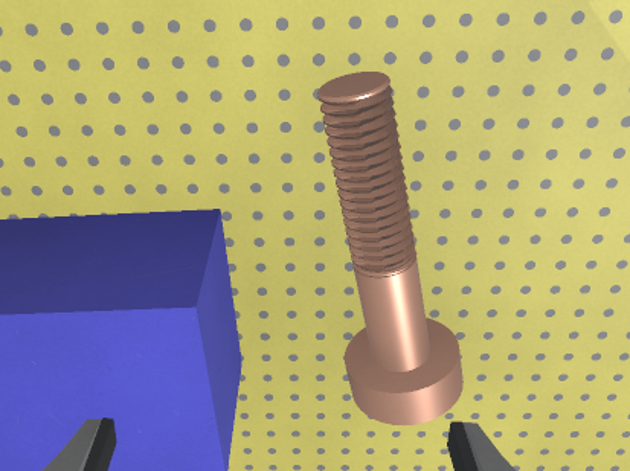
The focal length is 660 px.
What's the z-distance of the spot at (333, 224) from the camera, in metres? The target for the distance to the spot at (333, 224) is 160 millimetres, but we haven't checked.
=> 0.173 m
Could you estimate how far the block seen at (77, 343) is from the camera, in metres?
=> 0.139 m
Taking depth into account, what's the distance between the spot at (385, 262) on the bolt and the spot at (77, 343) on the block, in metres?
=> 0.071 m
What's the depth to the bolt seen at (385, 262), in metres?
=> 0.153 m
